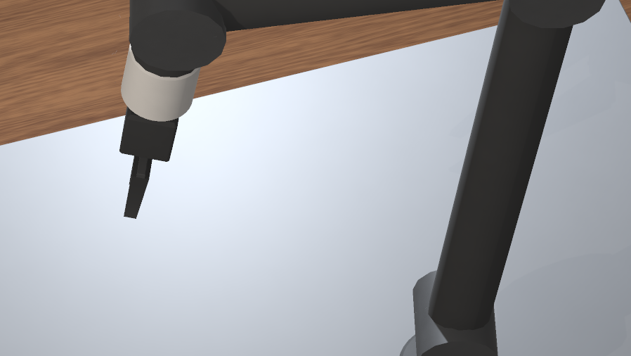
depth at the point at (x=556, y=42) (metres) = 2.36
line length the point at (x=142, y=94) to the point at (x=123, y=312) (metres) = 0.57
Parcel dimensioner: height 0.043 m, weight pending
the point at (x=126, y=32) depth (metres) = 4.14
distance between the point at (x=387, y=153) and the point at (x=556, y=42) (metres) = 0.74
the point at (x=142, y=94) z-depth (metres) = 2.41
